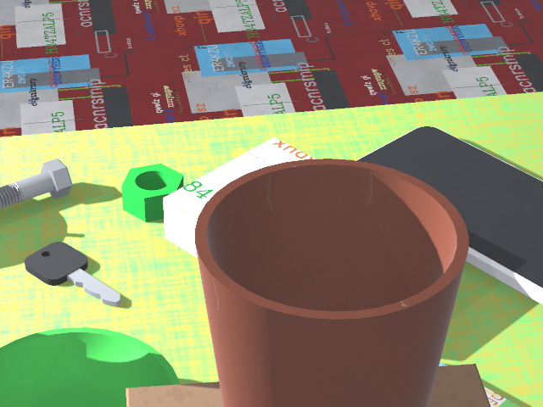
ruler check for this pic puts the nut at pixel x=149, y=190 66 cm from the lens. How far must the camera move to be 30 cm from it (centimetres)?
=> 36 cm
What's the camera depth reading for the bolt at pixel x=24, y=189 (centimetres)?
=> Approximately 66.5 cm
